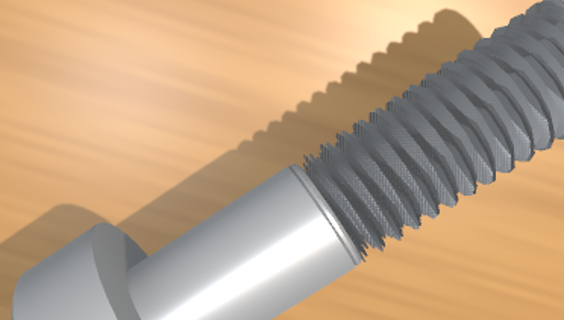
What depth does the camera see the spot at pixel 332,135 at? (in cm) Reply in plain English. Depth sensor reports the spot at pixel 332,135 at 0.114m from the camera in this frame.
The depth is 11.4 centimetres.
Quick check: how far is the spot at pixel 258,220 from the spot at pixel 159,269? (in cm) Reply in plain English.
Straight line: 1.7 centimetres.
